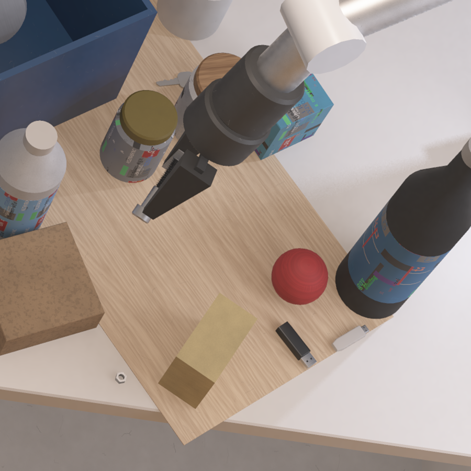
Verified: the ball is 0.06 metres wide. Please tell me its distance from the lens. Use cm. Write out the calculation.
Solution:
True span = 6.0 cm, as given
Endpoints: (271, 276), (327, 276)
Span in pixels = 327 - 271 = 56 px
Focal length: about 2080 px
Distance from the camera = focal length * true span / span in pixels = 2080 * 6.0 / 56 = 222.9 cm
